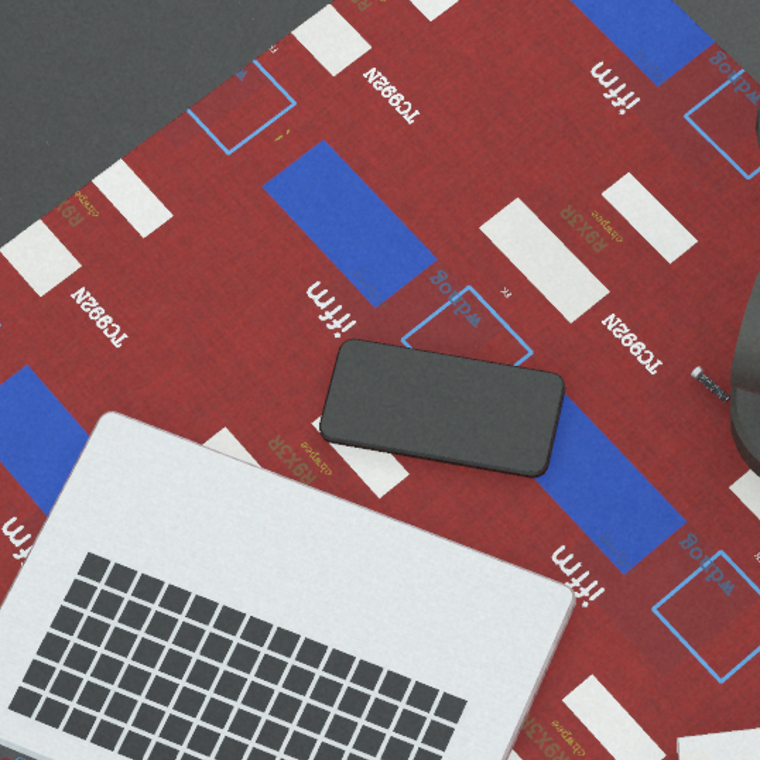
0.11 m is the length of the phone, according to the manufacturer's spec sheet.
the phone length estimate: 0.11 m.
